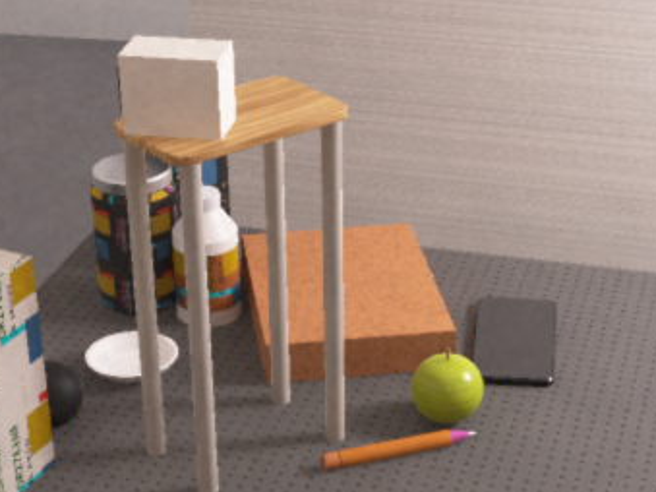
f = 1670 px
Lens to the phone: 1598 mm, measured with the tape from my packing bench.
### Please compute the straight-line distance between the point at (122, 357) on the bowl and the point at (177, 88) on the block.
403 mm

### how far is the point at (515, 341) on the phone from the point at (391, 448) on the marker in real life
228 mm

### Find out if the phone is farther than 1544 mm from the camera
yes

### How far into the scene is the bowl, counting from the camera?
1584 mm

